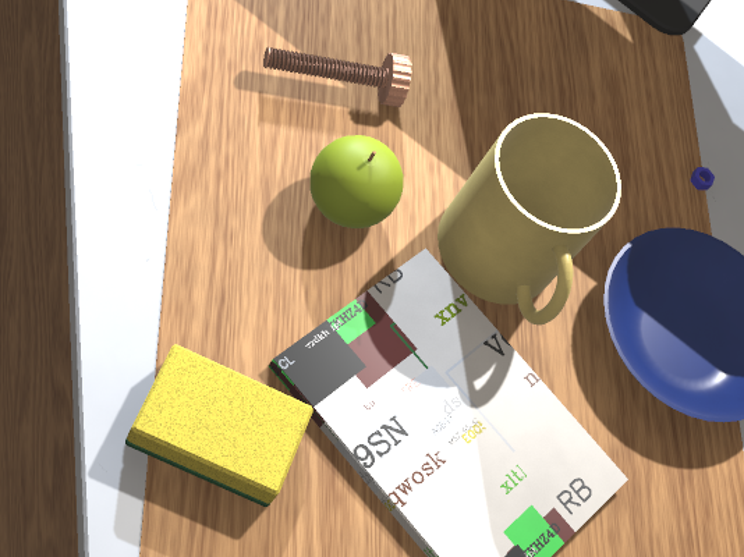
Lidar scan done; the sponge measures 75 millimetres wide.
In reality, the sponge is 75 millimetres wide.
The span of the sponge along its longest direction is 108 millimetres.
